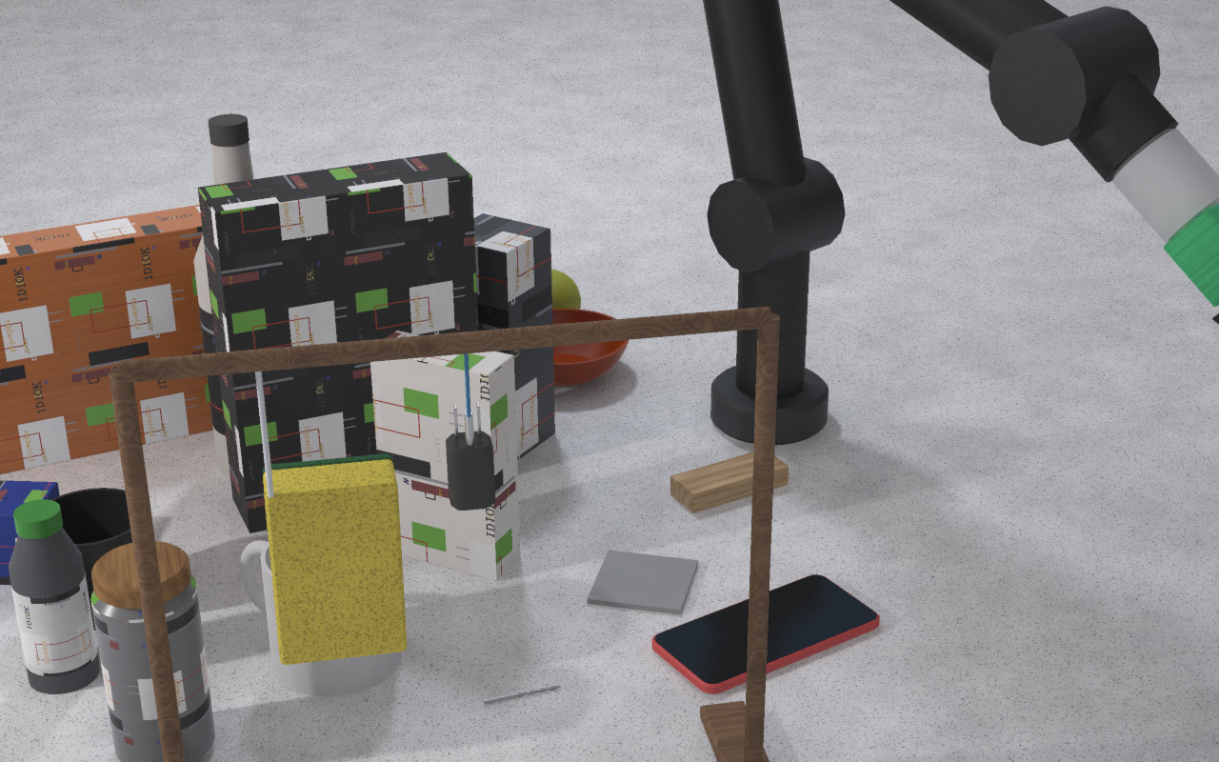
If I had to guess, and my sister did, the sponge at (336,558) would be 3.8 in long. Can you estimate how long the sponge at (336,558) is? approximately 4.6 in
